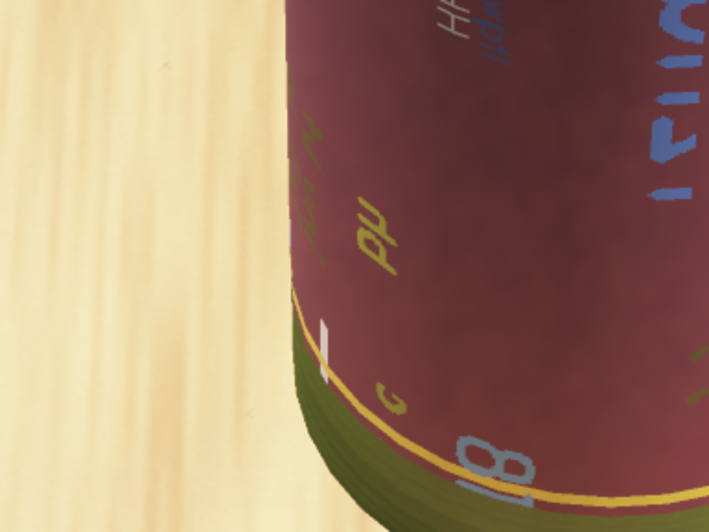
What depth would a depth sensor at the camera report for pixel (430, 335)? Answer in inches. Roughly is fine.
19
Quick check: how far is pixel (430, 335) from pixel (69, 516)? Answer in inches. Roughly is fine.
2
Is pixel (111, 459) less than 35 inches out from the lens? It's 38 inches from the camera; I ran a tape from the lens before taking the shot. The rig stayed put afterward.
no
